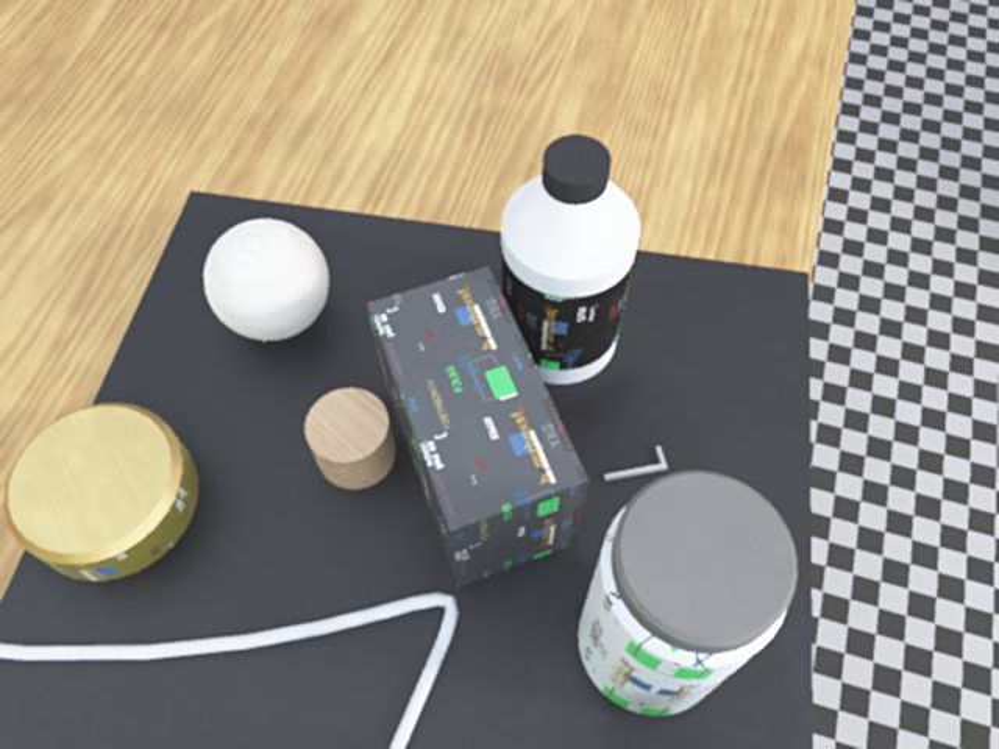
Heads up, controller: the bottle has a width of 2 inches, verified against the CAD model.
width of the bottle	2 inches
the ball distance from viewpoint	14.2 inches
